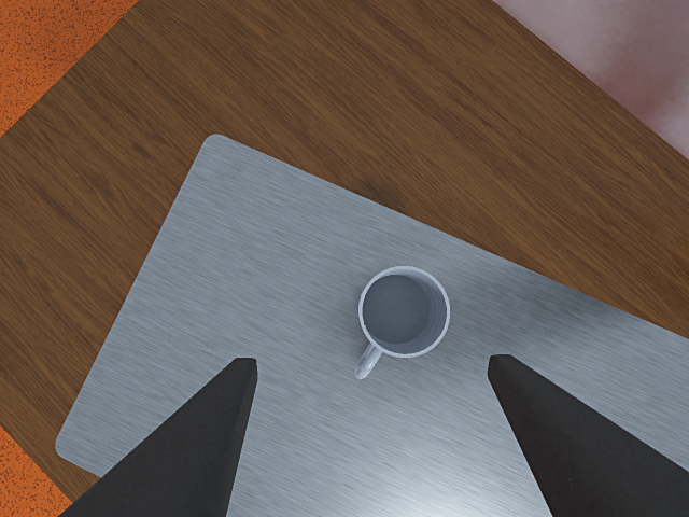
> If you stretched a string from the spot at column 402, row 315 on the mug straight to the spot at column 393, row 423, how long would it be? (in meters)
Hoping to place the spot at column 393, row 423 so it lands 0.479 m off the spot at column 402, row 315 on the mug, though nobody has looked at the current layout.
0.116
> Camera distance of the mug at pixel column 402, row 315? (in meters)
0.447
